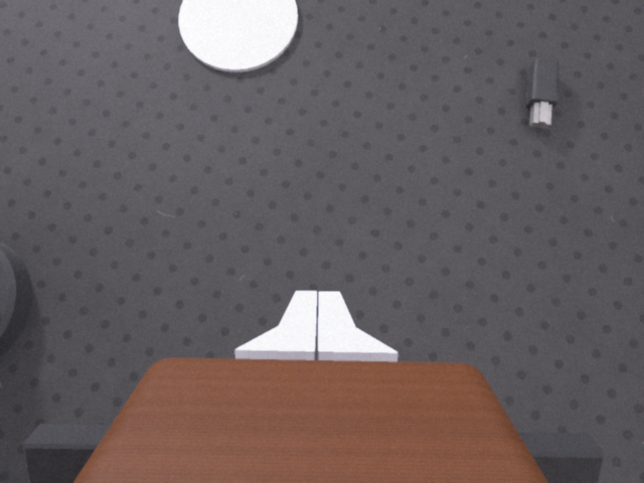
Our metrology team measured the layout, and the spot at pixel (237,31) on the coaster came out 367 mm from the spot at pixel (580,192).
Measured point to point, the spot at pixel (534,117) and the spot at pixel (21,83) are 504 mm apart.
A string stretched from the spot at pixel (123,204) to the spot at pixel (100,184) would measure 31 mm.
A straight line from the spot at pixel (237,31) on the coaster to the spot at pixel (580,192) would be 367 mm long.
